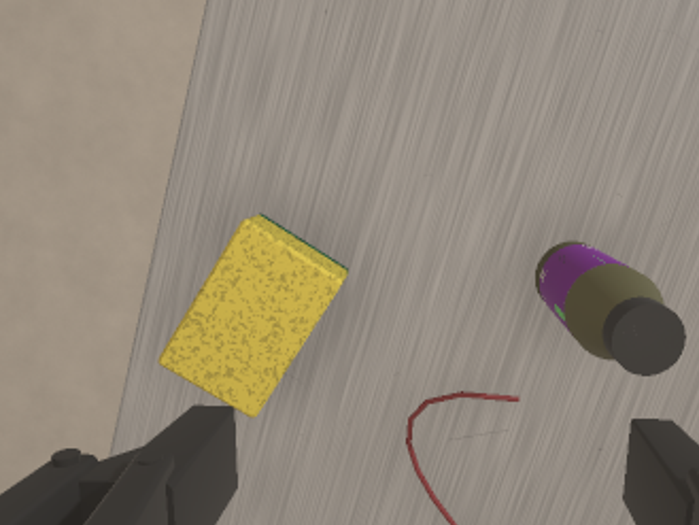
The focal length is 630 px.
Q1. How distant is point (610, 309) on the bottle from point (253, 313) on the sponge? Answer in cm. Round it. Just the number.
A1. 19

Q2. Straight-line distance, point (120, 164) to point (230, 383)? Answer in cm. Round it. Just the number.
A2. 90

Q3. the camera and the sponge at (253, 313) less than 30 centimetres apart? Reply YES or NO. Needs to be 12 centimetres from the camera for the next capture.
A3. NO.

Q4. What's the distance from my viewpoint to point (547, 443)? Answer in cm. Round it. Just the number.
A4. 39

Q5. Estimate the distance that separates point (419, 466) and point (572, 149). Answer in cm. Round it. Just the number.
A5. 22

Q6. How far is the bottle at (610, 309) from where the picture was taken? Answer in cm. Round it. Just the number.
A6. 25

